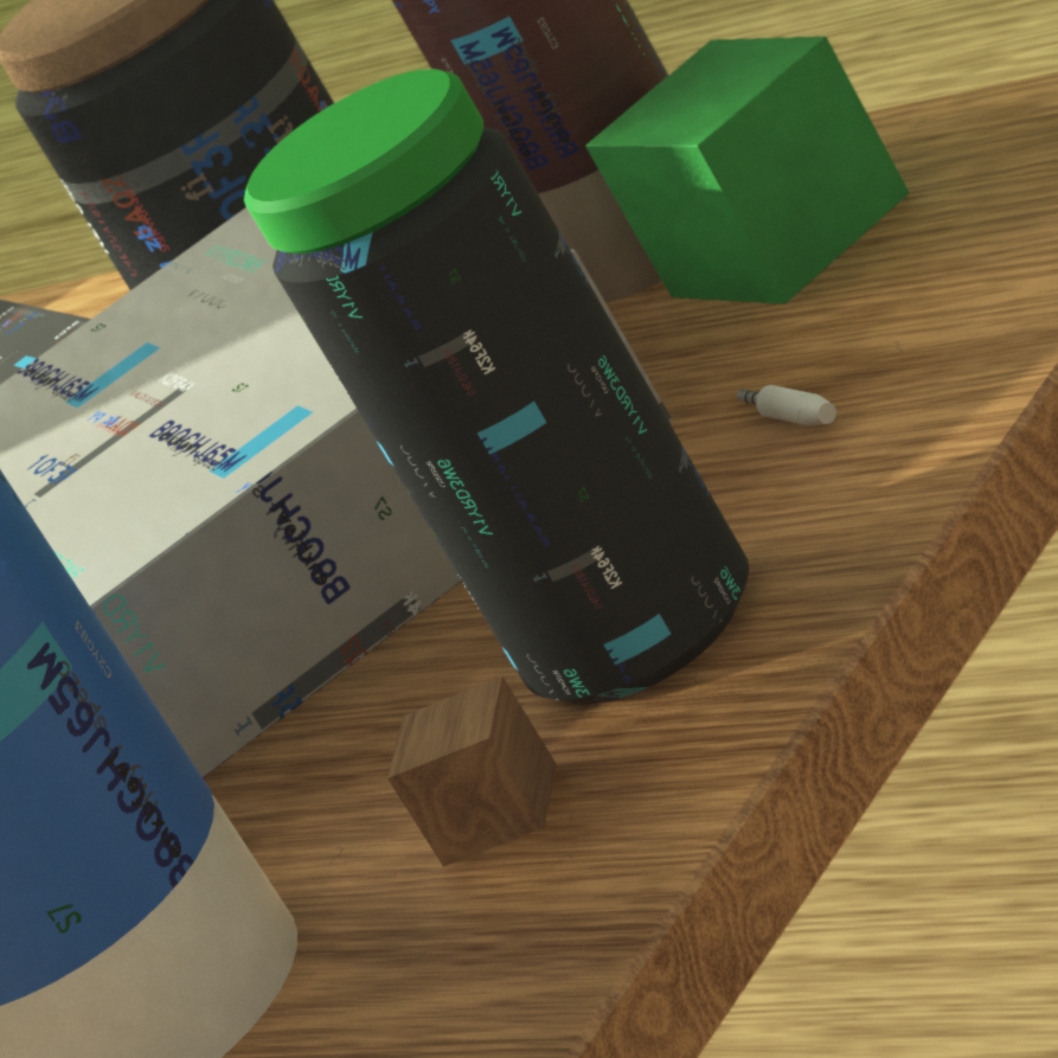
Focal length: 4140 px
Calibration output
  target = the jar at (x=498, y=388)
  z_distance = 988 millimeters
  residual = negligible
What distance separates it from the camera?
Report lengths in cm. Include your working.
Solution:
Distance from the camera ≈ 98.8 cm (as stated)
No estimate is needed, so the answer is 98.8 cm.
